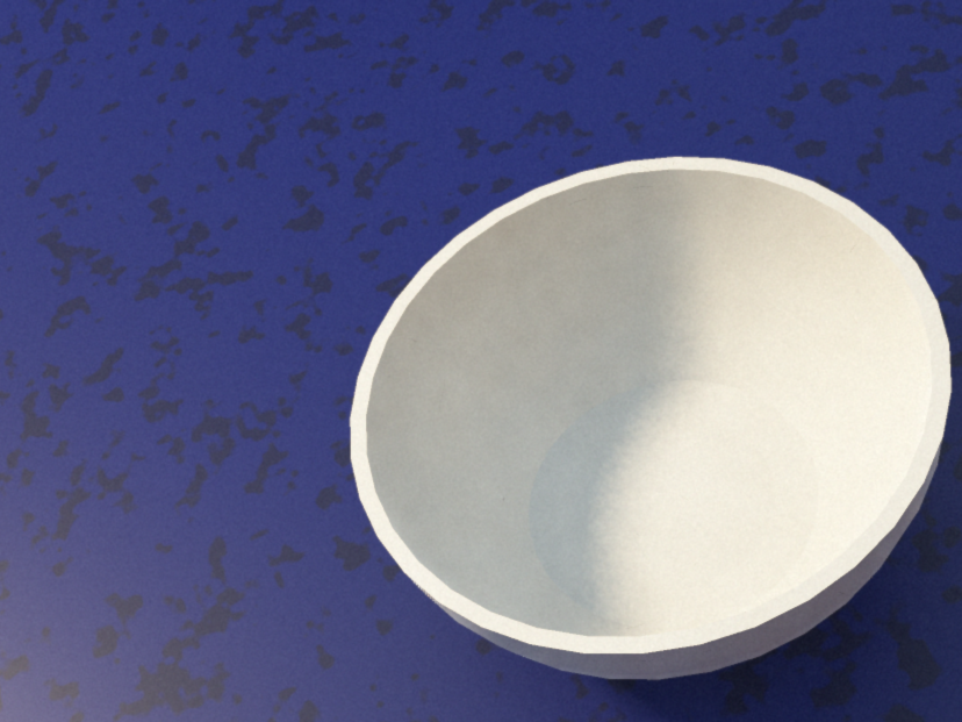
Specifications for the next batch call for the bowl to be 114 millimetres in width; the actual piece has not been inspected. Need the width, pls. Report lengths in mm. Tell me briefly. 104 millimetres or so.
